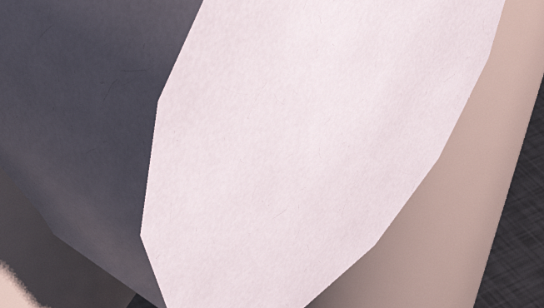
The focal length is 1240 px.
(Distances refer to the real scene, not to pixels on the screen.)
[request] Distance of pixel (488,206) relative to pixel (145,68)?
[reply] ~32.9 centimetres
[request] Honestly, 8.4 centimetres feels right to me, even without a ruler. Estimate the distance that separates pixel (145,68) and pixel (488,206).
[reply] ~32.9 centimetres
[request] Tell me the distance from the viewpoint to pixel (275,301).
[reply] ~23.9 centimetres
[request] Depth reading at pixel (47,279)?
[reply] ~22.8 centimetres
